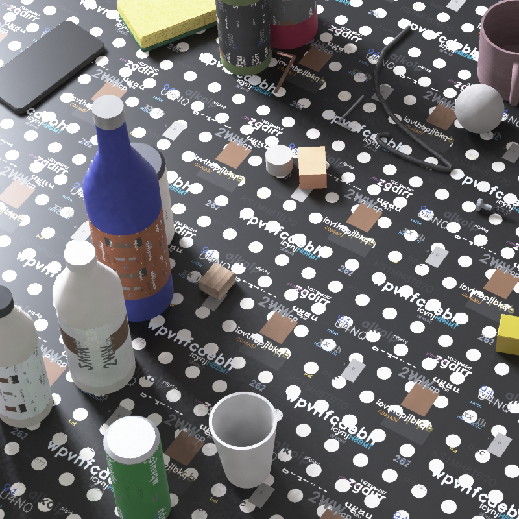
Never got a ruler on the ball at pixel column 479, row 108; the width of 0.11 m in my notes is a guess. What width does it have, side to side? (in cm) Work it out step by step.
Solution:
Distance: about 212.4 cm
Endpoints: (462, 126), (496, 91)
Apparent size = sqrt((496 - 462)^2 + (126 - 91)^2) = 49 px
Focal length: about 1870 px
Actual size = distance * apparent size / focal length = 212.4 * 49 / 1870 = 5.6 cm
